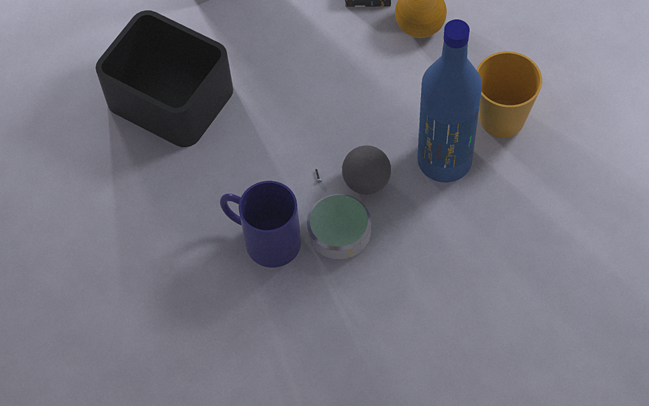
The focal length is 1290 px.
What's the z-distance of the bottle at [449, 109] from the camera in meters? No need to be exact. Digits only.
1.6
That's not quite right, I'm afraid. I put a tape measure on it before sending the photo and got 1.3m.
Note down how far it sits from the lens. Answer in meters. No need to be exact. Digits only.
1.3
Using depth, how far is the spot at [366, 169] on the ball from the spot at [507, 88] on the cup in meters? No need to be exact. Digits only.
0.2
